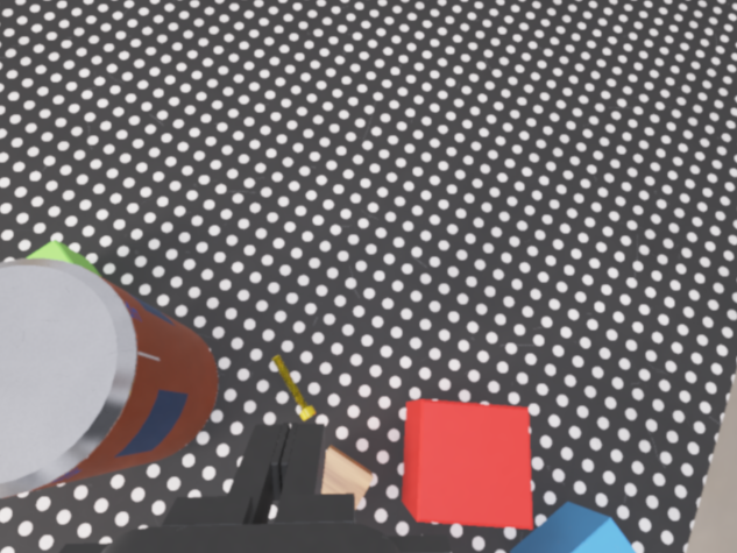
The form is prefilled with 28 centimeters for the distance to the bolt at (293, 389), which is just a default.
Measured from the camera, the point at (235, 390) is 24.3 centimeters away.
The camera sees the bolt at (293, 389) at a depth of 24 centimeters.
